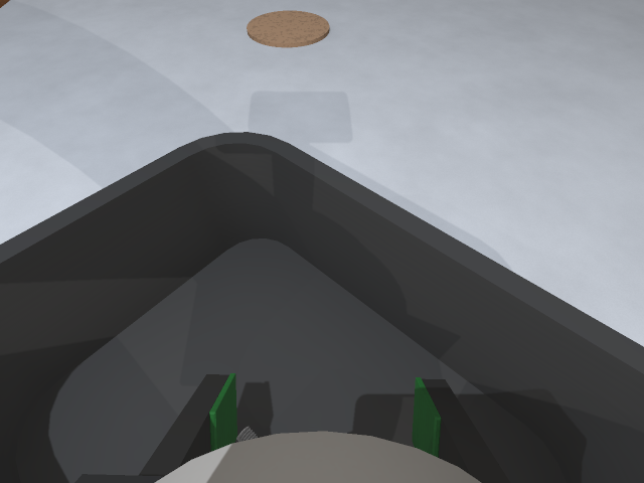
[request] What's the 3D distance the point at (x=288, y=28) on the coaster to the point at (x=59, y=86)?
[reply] 230 mm
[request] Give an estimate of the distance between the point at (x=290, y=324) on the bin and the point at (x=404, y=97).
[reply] 225 mm
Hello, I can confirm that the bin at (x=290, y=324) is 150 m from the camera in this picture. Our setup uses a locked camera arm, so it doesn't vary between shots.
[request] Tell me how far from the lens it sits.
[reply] 150 m can't be right. It looks like about 151 mm.
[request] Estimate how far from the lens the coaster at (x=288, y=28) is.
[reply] 355 mm
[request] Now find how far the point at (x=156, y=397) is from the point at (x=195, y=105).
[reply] 228 mm
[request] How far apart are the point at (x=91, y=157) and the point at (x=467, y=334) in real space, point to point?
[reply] 260 mm
